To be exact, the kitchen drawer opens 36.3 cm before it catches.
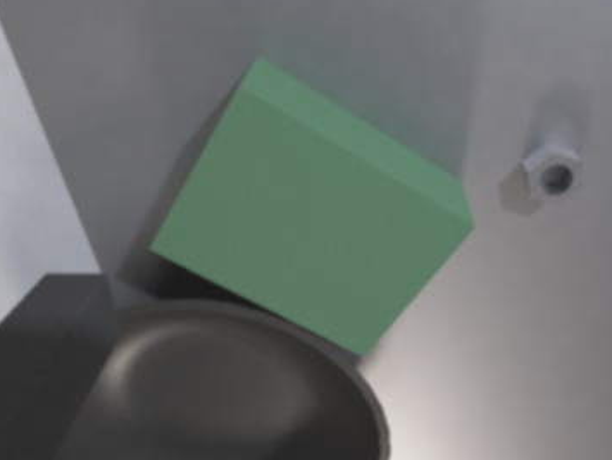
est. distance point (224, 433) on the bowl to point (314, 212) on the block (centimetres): 10.1
